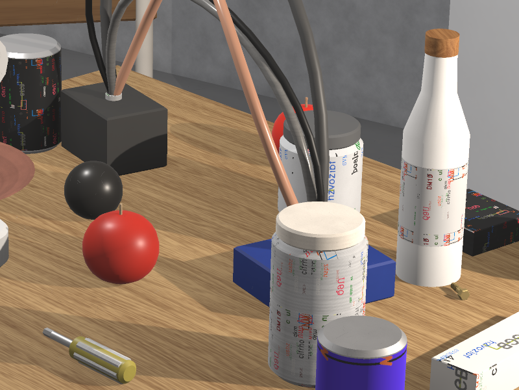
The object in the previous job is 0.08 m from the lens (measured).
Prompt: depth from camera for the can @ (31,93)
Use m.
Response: 2.19 m

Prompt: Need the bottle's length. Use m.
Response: 0.24 m

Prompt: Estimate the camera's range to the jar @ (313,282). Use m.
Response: 1.71 m

